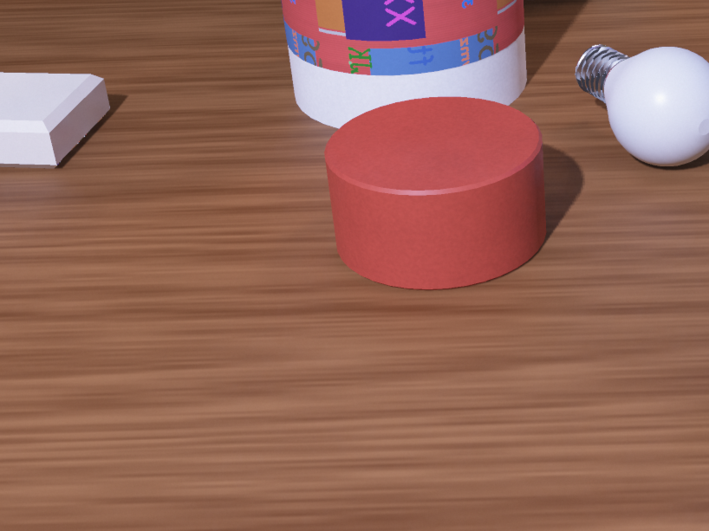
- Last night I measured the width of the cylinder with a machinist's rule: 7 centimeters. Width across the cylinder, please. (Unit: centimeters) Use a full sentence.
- Width-wise, the cylinder comes in at 7 cm.
